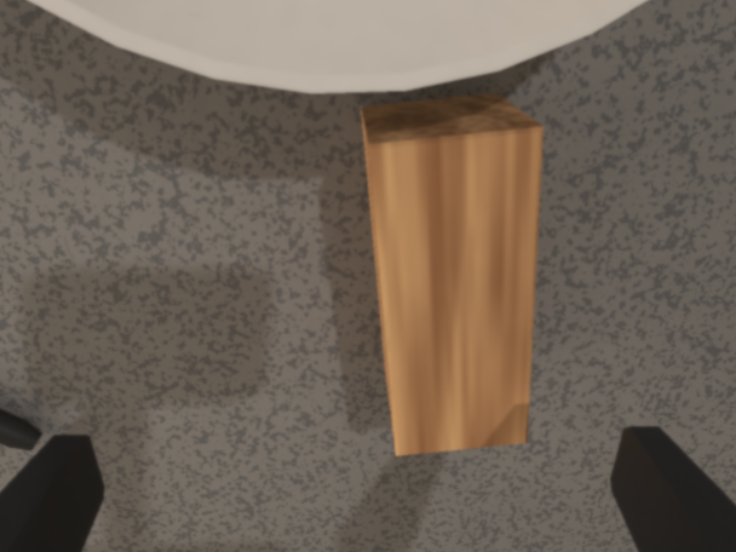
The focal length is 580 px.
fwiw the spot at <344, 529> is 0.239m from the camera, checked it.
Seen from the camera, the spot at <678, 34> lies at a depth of 0.157m.
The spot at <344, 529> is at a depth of 0.239m.
